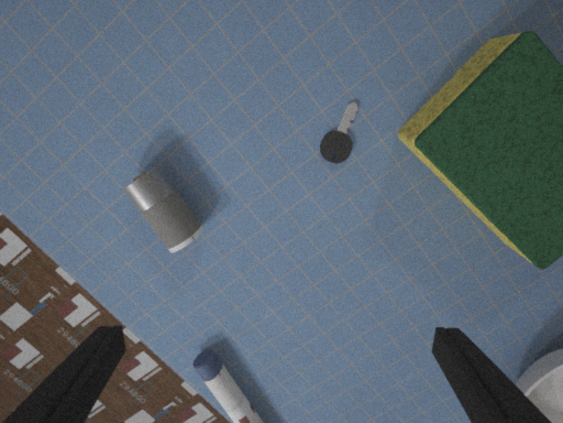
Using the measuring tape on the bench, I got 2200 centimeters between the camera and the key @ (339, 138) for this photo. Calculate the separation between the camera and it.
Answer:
I think there's been a mix-up: it looks like 22.9 centimeters, not 2200 centimeters.
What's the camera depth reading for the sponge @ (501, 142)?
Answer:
19.4 centimeters from the camera.
